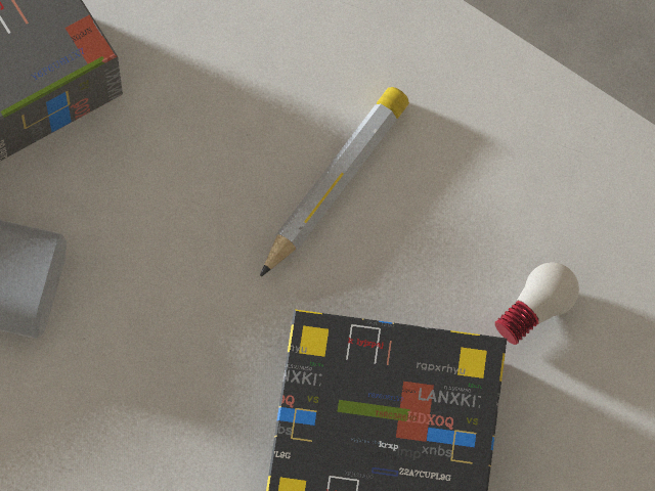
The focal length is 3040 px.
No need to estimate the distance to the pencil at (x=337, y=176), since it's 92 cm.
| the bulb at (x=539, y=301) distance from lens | 90 cm. |
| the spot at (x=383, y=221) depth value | 92.3 cm. |
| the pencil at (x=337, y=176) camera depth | 92 cm. |
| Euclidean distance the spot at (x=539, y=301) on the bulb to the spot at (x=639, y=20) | 51.7 cm. |
